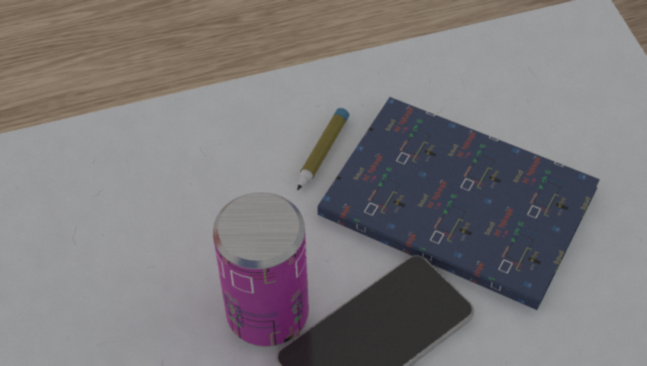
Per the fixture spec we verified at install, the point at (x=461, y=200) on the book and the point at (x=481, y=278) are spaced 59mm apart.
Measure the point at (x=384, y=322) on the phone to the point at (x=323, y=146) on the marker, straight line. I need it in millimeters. 139mm
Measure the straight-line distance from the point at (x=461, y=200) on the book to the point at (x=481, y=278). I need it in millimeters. 59mm
